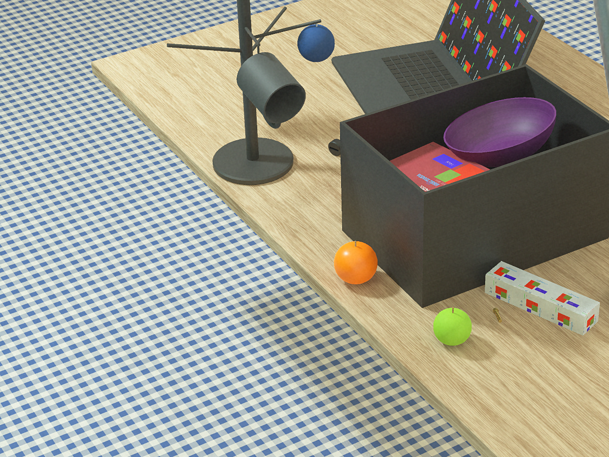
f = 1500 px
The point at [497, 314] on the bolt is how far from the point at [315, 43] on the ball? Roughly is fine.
about 0.6 m
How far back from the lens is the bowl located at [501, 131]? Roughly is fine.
about 2.6 m
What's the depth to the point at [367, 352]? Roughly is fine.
about 3.6 m
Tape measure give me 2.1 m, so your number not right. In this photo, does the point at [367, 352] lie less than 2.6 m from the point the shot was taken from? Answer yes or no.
yes
